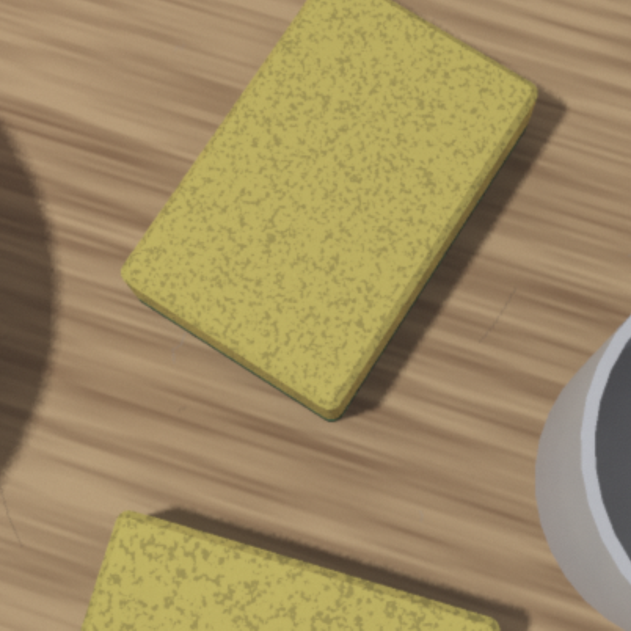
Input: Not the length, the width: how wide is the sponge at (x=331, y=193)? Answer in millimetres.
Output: Around 70 millimetres
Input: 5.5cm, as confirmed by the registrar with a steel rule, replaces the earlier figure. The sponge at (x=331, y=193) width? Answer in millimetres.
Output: 55 millimetres
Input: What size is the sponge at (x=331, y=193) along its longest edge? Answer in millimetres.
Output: Around 84 millimetres
